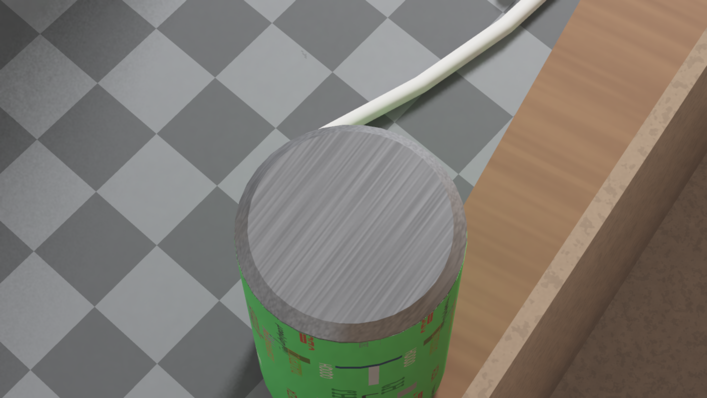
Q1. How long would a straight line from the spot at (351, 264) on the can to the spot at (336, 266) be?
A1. roughly 0.4 cm

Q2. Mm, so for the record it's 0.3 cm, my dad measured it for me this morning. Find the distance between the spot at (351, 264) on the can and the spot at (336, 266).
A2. From what you told me, 0.3 cm.

